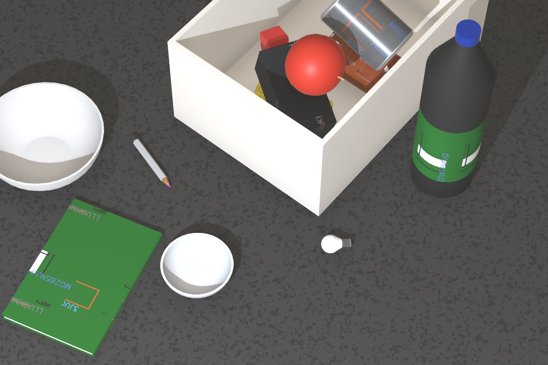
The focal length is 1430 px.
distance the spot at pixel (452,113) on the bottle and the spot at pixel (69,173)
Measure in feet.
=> 1.8
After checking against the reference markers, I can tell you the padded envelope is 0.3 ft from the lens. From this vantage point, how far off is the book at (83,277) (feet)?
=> 6.1
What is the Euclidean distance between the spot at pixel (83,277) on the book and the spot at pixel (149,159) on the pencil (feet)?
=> 0.7
